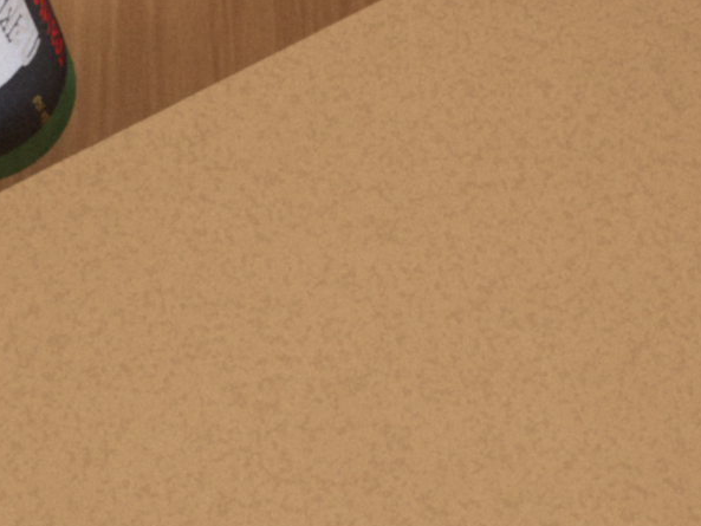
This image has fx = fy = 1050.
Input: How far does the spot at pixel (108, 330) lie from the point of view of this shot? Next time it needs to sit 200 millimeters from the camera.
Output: 236 millimeters
